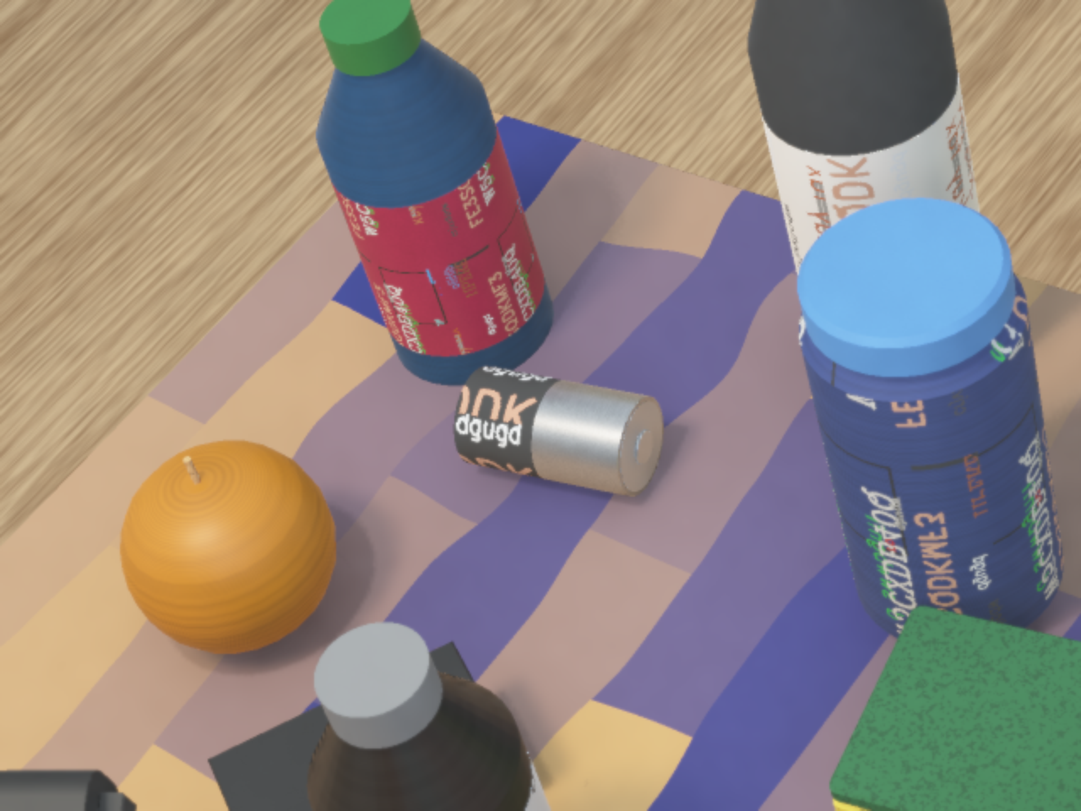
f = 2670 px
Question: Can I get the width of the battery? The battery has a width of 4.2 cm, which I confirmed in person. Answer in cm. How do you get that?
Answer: Physical span ≈ 4.2 cm (from the question)
So the width is 4.2 cm.
